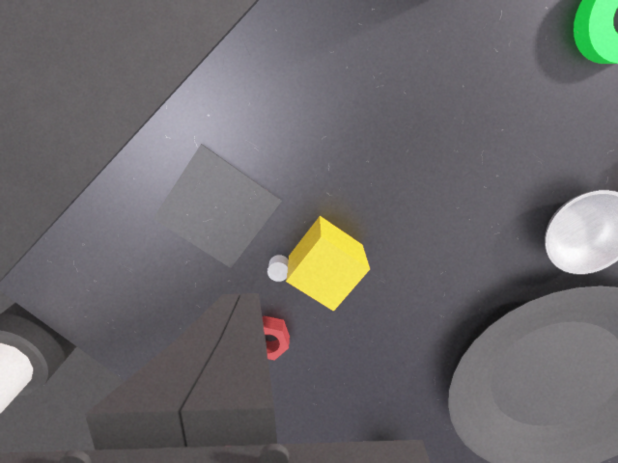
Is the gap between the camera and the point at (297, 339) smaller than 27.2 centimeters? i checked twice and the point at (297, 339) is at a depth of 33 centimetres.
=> No.
